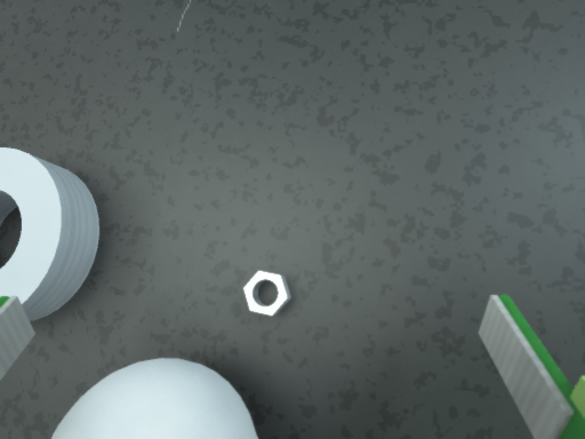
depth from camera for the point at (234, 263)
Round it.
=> Approx. 14 cm
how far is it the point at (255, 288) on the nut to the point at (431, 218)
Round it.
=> Approx. 6 cm
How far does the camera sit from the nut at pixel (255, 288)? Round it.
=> Approx. 13 cm
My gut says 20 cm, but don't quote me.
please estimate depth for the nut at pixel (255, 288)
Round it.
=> Approx. 13 cm
